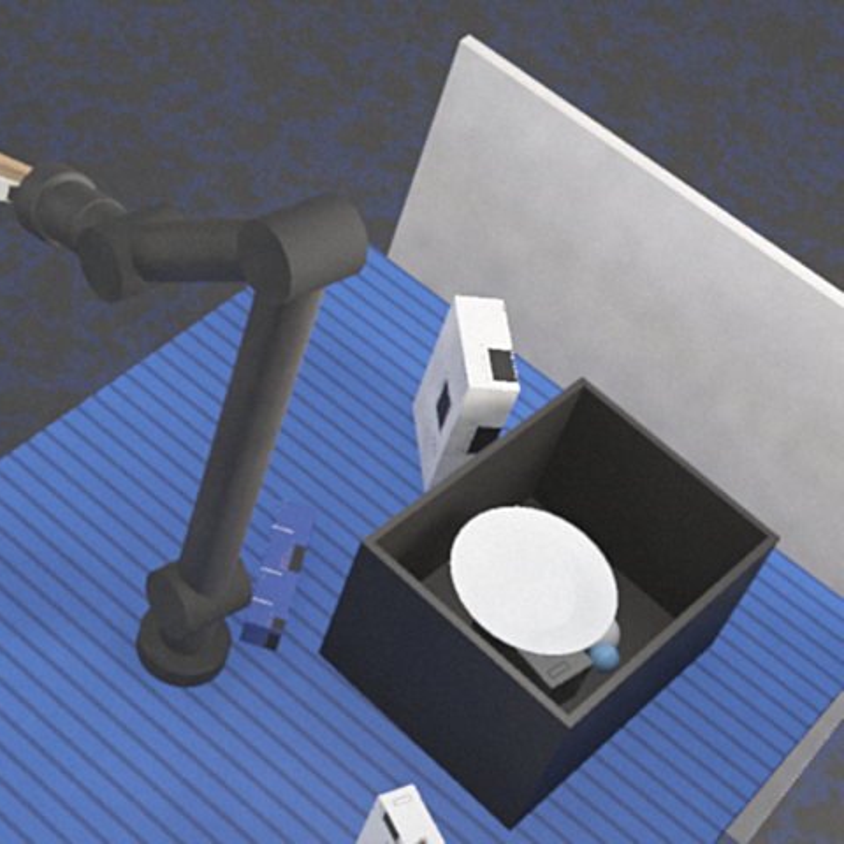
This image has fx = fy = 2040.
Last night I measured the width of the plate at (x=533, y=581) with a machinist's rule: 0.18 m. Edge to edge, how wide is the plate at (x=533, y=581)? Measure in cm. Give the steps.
True span = 18.0 cm (from the question)
There's nothing to calculate: the width is 18.0 cm.
